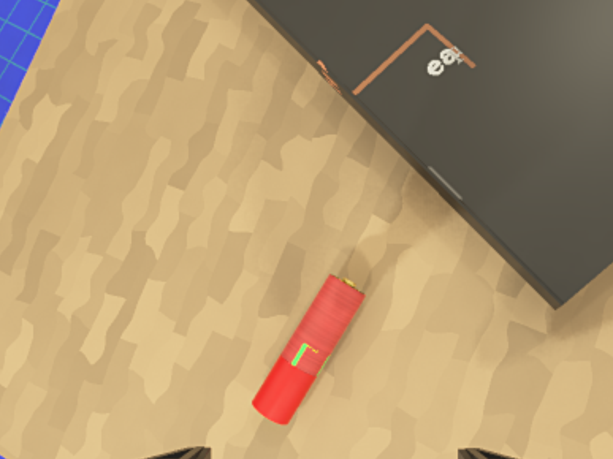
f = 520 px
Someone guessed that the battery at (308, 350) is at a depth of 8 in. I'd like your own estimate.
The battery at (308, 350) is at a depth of 6 in.
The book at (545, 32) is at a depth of 6 in.
